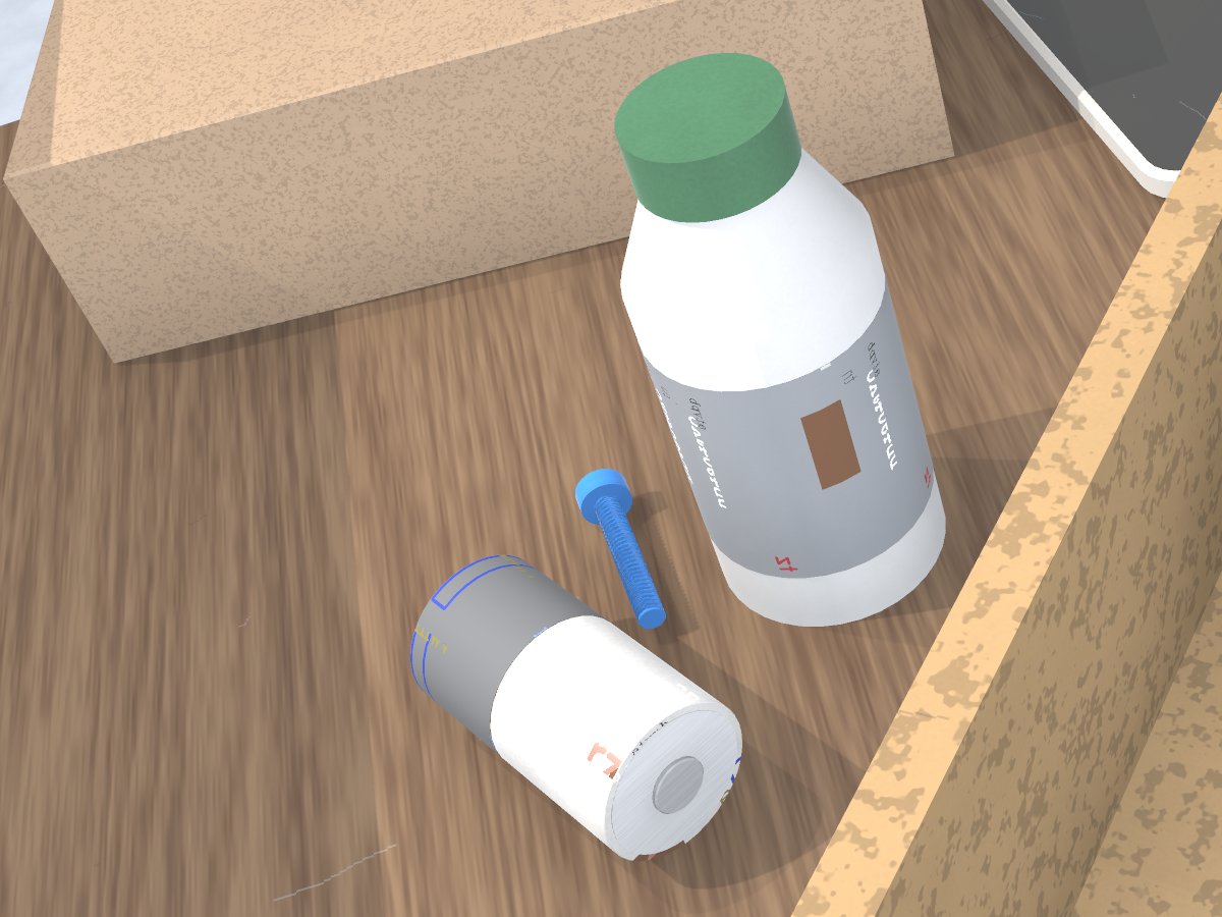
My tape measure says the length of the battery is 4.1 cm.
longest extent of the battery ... 4.1 cm
